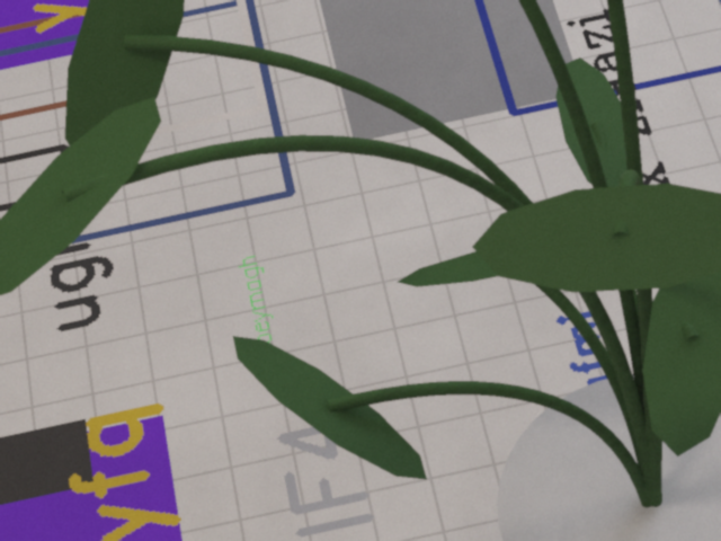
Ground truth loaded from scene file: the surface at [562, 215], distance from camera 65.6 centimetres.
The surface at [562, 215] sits 65.6 centimetres from the camera.
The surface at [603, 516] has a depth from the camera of 91.3 centimetres.
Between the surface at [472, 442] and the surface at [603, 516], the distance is 17.3 centimetres.
